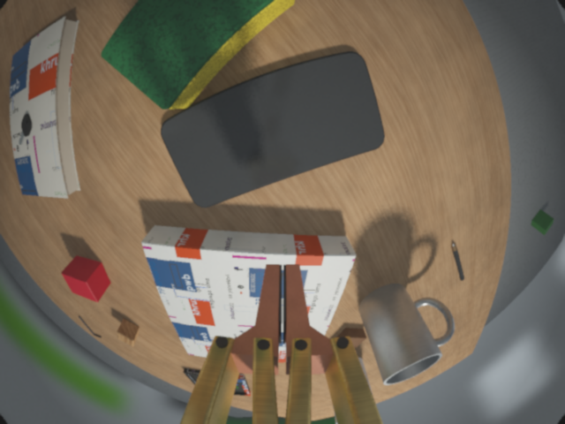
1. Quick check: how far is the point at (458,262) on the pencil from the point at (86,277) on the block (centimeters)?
about 45.2 centimetres
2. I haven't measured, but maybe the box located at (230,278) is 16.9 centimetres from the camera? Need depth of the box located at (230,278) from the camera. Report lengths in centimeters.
about 16.7 centimetres
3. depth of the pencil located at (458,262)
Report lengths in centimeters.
about 21 centimetres
